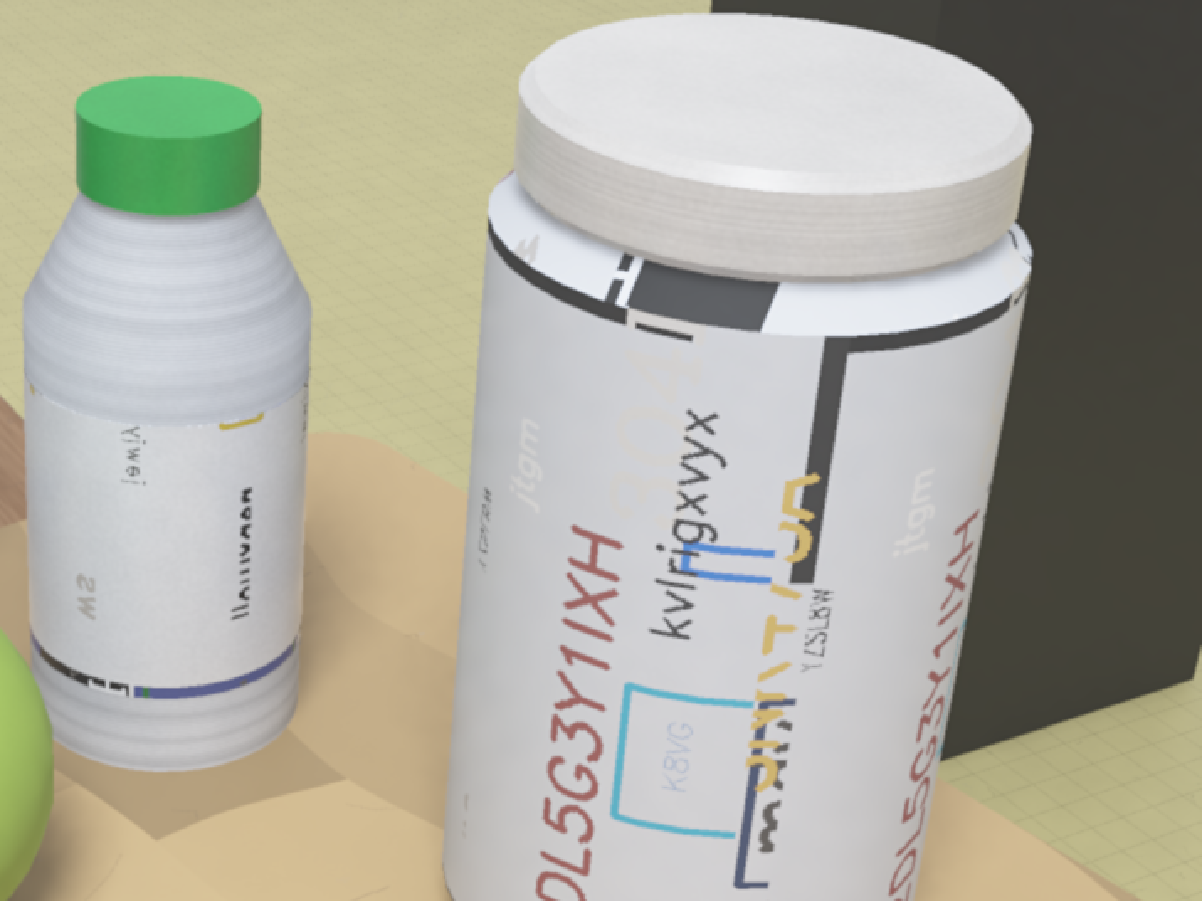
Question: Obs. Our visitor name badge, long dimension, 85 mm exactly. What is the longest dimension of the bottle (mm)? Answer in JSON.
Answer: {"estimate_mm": 119}

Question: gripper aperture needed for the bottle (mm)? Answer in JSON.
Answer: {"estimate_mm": 47}

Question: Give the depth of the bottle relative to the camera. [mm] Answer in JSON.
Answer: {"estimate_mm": 401}

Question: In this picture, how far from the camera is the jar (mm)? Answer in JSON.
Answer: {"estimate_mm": 329}

